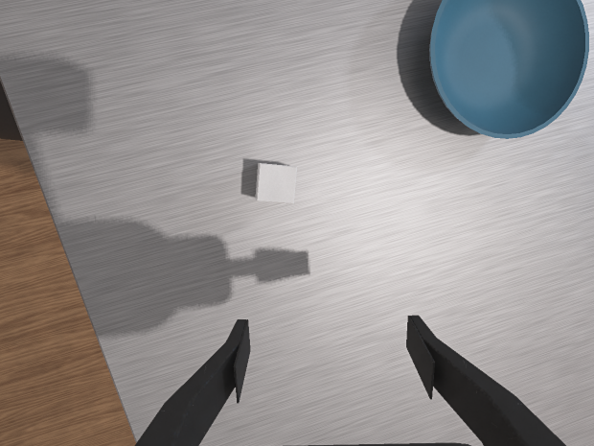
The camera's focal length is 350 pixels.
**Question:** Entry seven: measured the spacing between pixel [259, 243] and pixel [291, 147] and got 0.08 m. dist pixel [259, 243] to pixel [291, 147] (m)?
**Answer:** 0.08 m

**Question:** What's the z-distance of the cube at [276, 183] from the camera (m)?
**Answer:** 0.245 m

